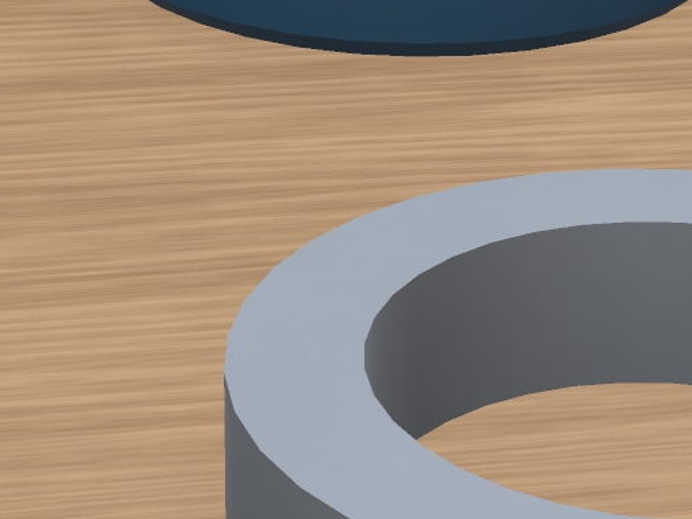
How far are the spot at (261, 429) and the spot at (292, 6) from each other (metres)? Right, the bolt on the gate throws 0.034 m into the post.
Just about 0.17 m.

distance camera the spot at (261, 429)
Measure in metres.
It's about 0.37 m away.

